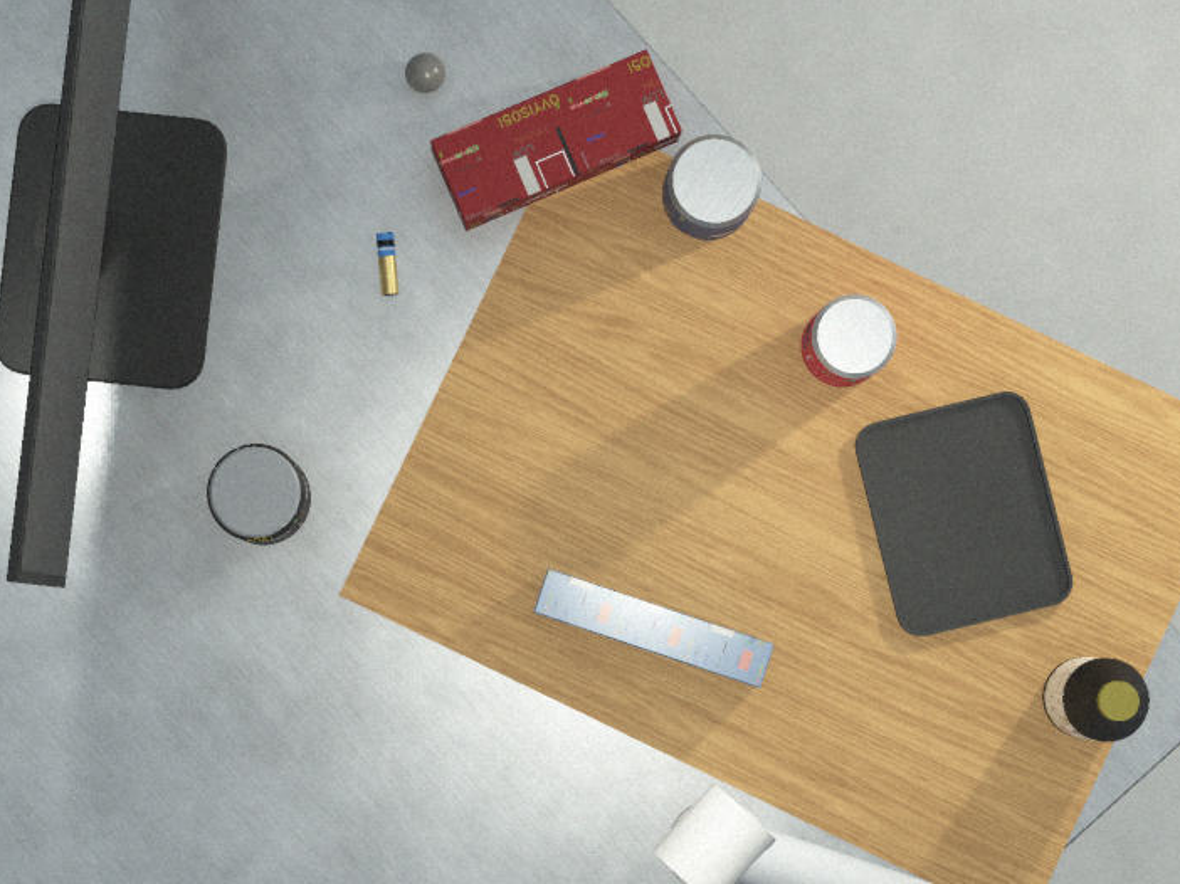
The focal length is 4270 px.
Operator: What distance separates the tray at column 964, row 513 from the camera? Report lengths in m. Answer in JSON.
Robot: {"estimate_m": 3.42}
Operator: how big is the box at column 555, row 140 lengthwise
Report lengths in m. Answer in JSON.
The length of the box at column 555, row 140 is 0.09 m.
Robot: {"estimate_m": 0.09}
